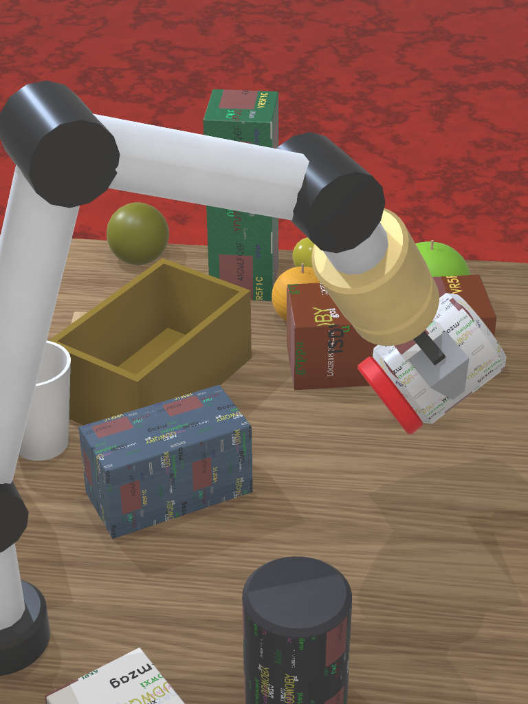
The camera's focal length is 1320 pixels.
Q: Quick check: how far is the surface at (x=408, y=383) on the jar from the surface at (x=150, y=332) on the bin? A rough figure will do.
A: ~14 in.
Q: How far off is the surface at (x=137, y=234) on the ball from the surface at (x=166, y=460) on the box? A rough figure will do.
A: ~15 in.
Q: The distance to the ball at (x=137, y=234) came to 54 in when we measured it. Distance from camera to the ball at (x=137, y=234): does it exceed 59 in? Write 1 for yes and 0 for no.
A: 0
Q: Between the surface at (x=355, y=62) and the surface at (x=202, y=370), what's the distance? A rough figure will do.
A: ~113 in.
